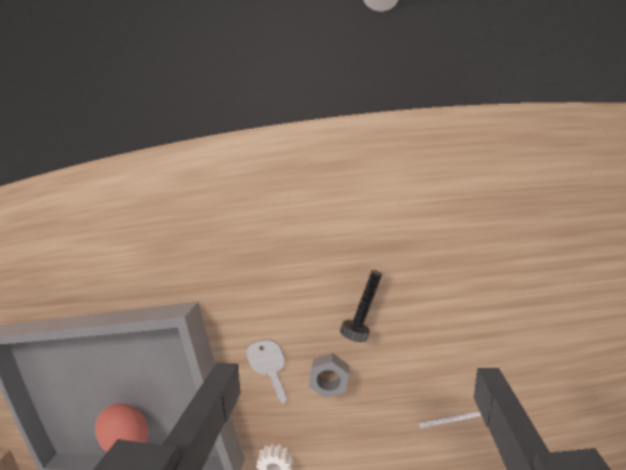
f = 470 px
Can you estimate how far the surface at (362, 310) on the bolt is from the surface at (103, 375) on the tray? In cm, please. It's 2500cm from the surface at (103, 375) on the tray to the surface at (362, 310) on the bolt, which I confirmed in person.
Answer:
It looks closer to 21.5cm, so I'd double-check that 2500cm.
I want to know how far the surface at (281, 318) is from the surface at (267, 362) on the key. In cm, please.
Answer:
3.5cm
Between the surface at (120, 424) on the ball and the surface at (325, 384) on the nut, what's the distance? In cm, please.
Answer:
15.6cm
